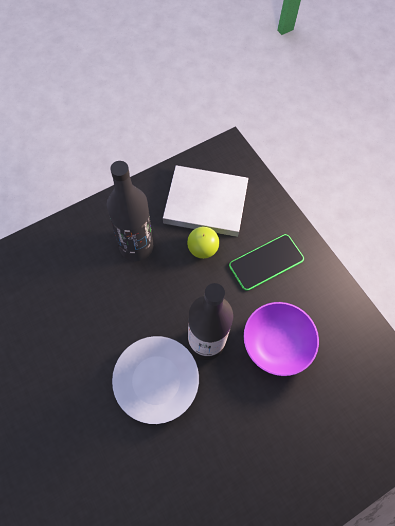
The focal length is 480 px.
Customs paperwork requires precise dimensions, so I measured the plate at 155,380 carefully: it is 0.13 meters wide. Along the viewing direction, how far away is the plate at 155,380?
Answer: 0.735 meters
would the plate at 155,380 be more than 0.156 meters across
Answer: No
